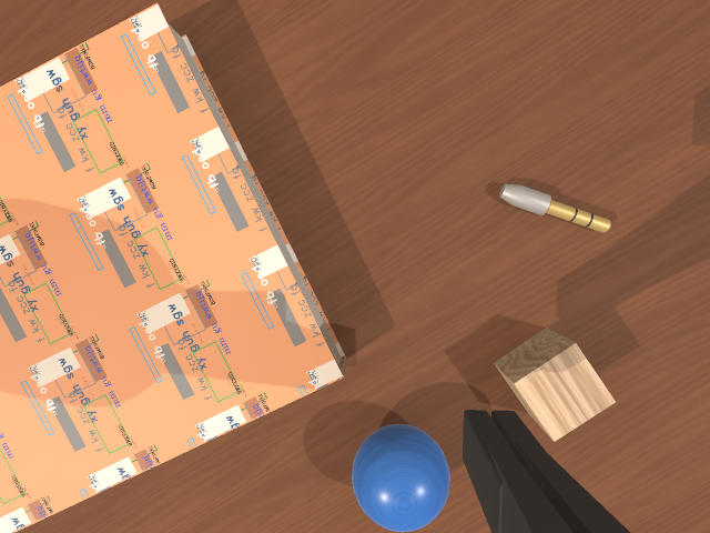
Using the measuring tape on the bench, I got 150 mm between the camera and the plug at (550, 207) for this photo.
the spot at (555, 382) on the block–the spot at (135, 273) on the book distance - 132 mm
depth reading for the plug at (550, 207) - 150 mm
